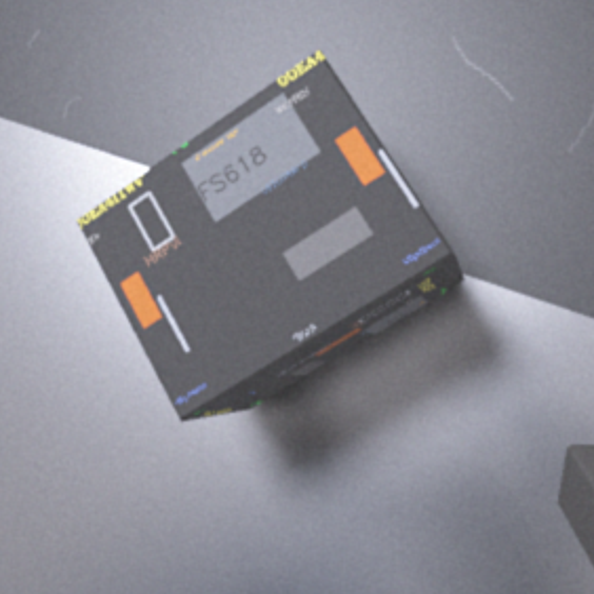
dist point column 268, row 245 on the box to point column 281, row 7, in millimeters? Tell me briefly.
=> About 102 millimetres, straight-line.
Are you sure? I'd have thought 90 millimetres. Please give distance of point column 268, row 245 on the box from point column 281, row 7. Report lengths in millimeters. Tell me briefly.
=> About 102 millimetres apart.
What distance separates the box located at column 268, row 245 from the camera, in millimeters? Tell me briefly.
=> Looks like 182 millimetres.
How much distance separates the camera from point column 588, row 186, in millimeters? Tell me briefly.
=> About 222 millimetres from the camera.
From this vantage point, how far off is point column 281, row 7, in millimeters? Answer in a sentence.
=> It's roughly 247 millimetres from the lens.
